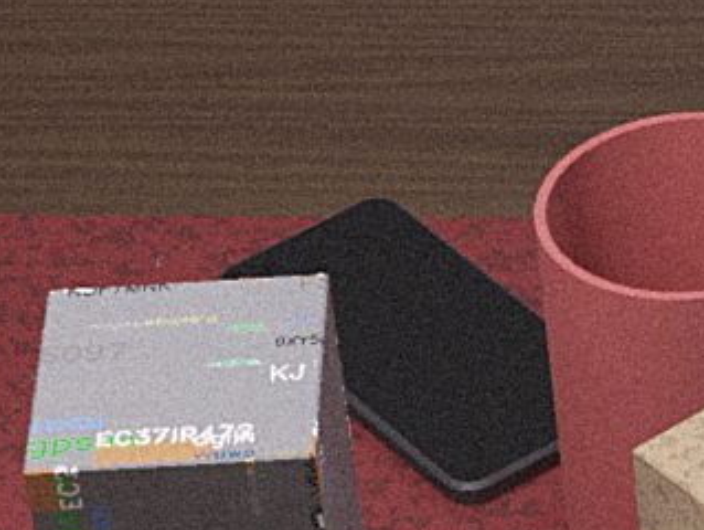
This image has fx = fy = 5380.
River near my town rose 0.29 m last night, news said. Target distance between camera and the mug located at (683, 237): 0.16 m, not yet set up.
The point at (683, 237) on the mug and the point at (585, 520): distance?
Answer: roughly 0.09 m
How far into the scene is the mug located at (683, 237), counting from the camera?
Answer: roughly 1.56 m
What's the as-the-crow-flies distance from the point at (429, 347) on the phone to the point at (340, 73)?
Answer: roughly 1.38 m
